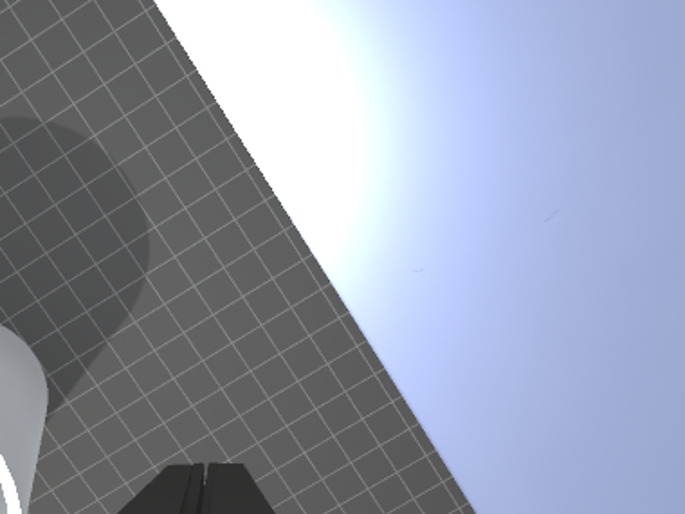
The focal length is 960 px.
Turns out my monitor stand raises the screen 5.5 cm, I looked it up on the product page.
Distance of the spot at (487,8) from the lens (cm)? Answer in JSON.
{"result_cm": 30.3}
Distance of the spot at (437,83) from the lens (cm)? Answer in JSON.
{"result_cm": 30.6}
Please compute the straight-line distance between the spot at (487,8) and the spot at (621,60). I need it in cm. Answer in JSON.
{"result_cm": 4.6}
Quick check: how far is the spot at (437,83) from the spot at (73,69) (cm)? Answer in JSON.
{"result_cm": 11.4}
